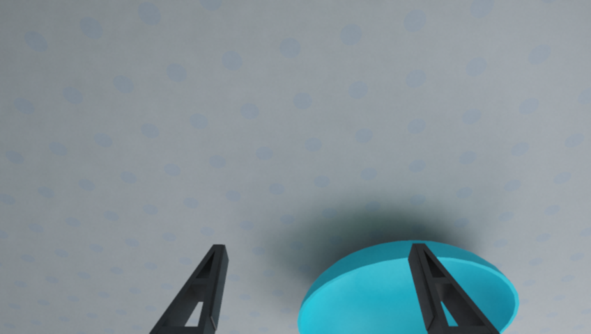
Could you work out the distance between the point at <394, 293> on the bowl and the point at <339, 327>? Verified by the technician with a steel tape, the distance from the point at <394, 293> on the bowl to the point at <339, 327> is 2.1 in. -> 2.1 in
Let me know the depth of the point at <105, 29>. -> Approximately 6.4 in
